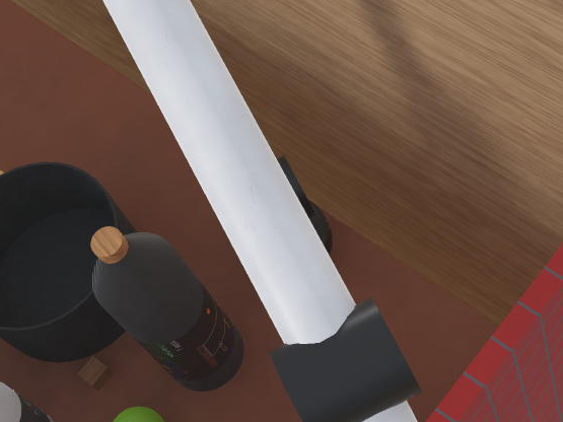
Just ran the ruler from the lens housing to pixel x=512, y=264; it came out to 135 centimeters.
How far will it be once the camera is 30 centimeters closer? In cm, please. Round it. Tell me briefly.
That would be 105 centimeters.
